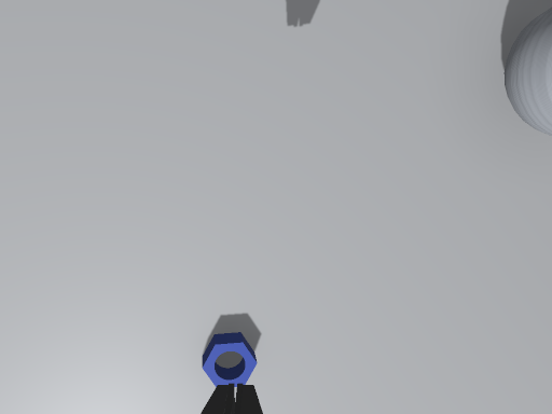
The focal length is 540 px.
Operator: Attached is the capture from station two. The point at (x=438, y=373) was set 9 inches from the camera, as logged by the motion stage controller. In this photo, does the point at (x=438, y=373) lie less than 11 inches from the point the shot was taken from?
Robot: yes
